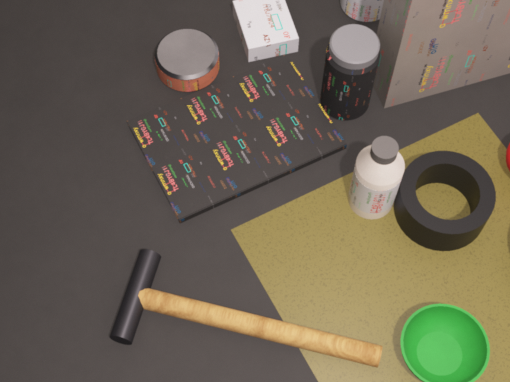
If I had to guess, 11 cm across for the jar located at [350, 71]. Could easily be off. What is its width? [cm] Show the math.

Distance from the camera ≈ 97.9 cm
Edge pixels: (324, 67), (374, 77)
Span in the image = √((374 - 324)² + (77 - 67)²) = 51 px
Focal length ≈ 810 px
Physical span = distance from the camera × span in the image / focal length = 97.9 × 51 / 810 = 6.2 cm
